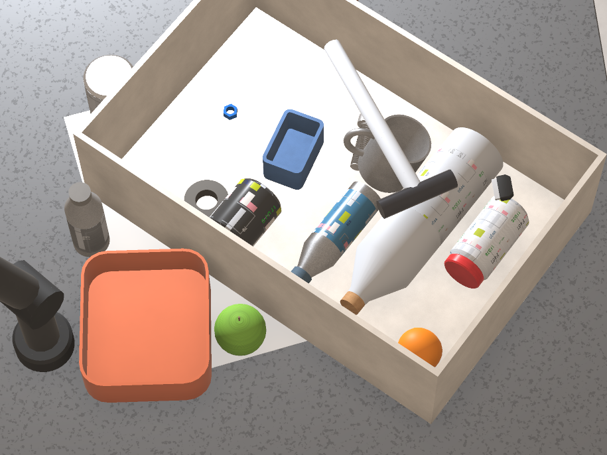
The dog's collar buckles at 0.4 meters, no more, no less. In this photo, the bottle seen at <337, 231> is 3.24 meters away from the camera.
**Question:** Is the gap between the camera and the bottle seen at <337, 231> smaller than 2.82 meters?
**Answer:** No

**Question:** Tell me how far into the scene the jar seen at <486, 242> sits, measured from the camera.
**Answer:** 3.21 meters

